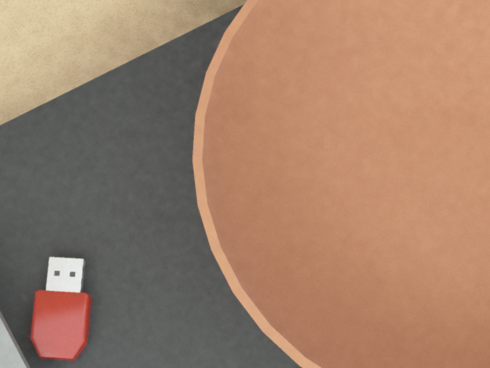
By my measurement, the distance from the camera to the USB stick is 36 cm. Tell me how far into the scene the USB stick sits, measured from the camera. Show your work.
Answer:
Distance ≈ 36.0 cm (given)
There's nothing to calculate: the depth is 36.0 cm.
